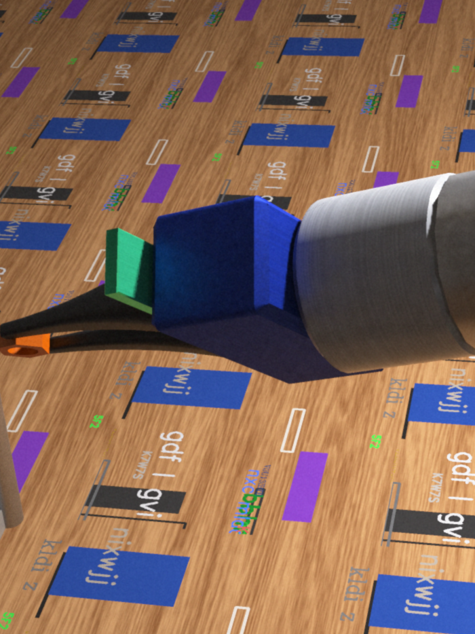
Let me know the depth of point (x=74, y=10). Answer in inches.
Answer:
Somewhere near 67.4 inches.
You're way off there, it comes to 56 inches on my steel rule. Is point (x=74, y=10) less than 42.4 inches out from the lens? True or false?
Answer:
False
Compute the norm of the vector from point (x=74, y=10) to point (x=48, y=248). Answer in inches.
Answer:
It comes to 16.6 inches.
